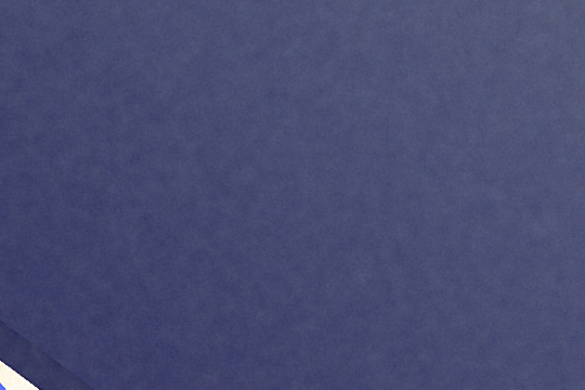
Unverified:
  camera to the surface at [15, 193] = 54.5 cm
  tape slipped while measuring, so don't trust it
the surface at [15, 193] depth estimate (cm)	67.7
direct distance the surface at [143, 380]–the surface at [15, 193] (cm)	4
